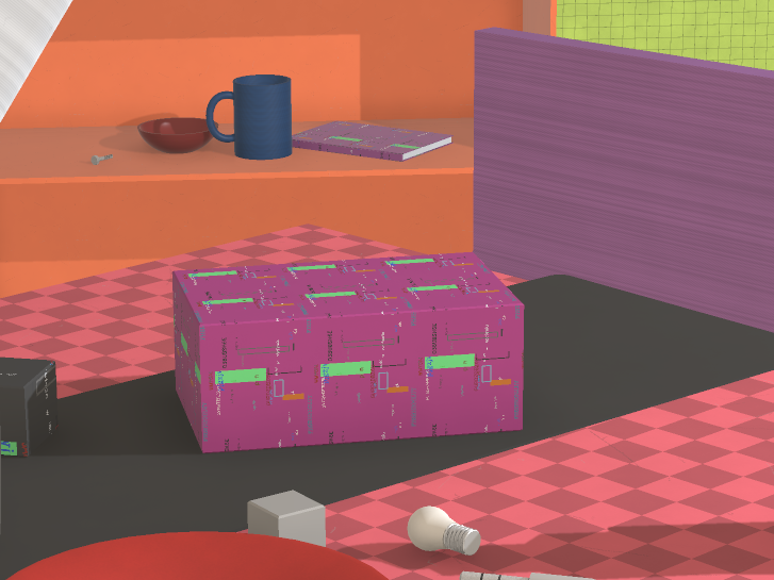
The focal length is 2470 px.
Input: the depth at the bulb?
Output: Around 1.07 meters.
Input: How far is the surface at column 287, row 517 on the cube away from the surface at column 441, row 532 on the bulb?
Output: roughly 0.07 meters
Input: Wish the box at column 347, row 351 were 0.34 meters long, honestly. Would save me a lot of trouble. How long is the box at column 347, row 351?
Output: Somewhere around 0.18 meters.
